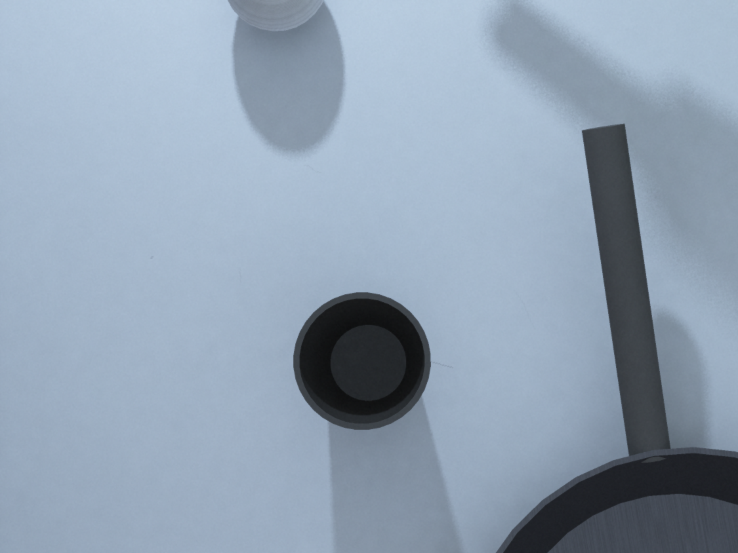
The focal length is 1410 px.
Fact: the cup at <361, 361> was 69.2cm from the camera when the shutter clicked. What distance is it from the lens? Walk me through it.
Distance from the camera = 69.2 cm (from the question)
Answer: 69.2 cm
